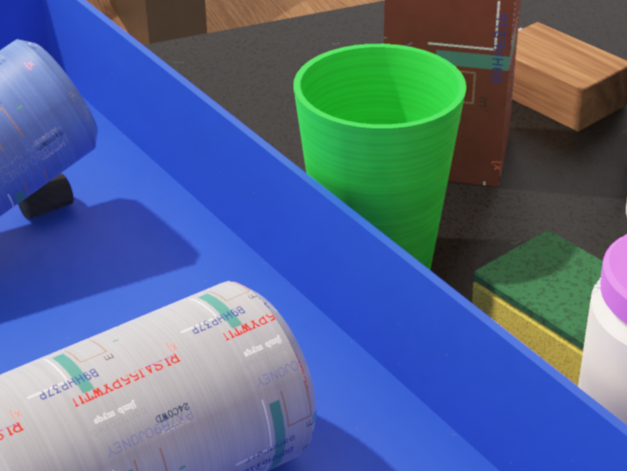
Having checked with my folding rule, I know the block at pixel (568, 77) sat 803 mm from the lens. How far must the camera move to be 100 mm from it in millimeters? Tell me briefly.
It works out to 703 mm.

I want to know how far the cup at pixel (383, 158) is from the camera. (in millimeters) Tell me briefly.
The depth is 611 mm.

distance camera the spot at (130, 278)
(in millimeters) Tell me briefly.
Depth: 687 mm.

